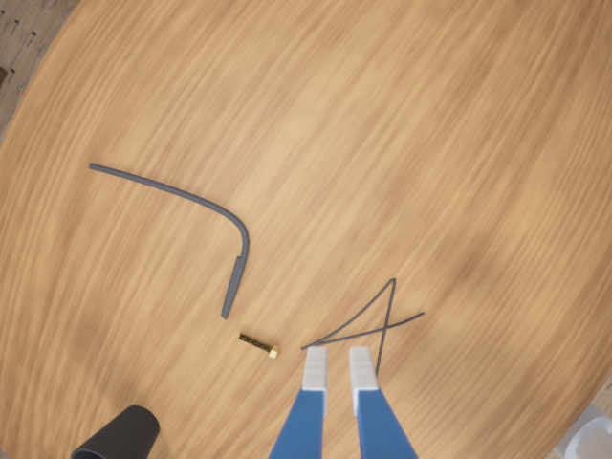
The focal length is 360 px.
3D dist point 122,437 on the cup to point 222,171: 0.295 metres
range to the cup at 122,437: 0.3 metres
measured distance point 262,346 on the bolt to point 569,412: 0.409 metres
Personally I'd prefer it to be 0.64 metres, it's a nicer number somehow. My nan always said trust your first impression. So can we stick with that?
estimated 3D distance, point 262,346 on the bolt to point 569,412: 0.409 metres
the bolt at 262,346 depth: 0.344 metres
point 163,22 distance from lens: 0.331 metres
